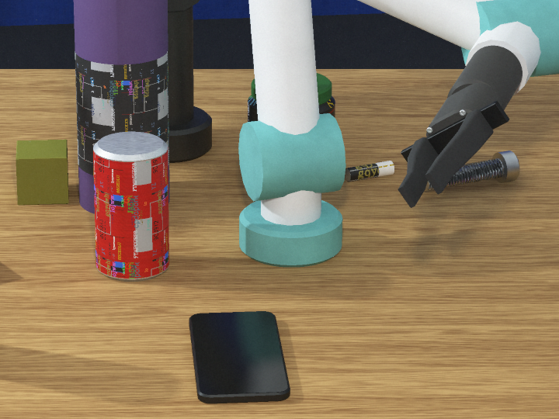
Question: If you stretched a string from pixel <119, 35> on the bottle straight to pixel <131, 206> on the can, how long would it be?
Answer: 0.19 m

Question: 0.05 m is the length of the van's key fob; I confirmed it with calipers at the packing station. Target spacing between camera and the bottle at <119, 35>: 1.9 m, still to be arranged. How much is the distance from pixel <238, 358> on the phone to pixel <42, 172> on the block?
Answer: 0.4 m

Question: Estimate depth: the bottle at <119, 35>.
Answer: 2.02 m

